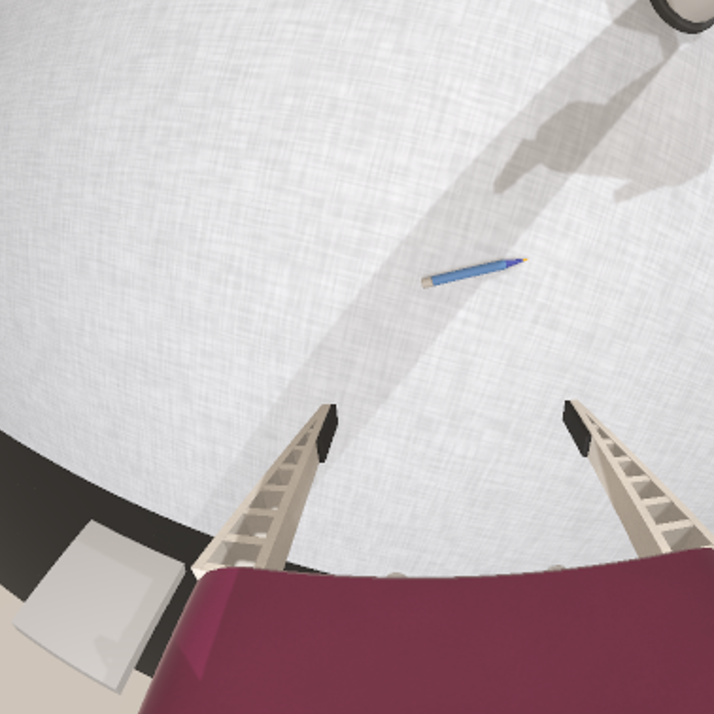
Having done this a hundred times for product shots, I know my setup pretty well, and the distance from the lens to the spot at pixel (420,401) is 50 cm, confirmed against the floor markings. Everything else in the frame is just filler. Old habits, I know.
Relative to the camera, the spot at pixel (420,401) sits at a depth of 50 cm.
